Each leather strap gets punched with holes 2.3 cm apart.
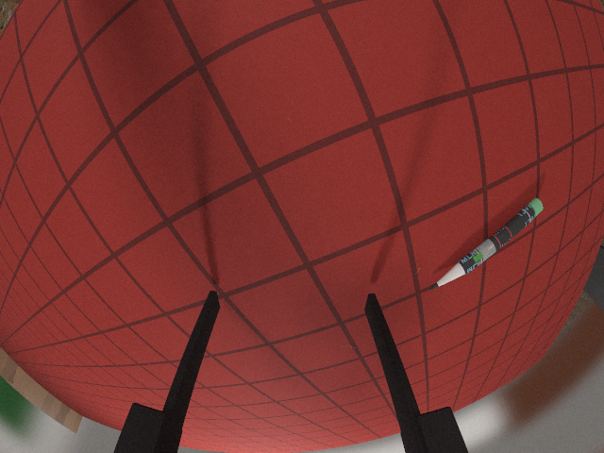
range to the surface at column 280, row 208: 11 cm
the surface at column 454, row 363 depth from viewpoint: 20.4 cm
